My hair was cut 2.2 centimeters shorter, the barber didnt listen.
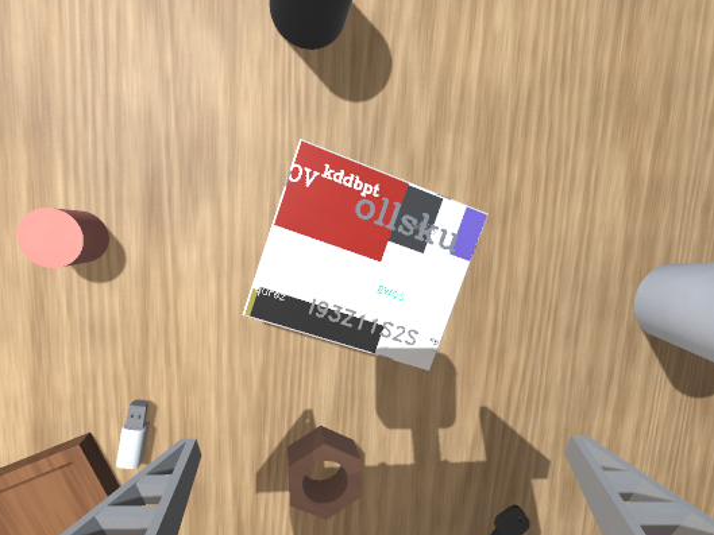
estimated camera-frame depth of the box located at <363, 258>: 18.9 centimeters
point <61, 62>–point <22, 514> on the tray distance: 22.4 centimeters
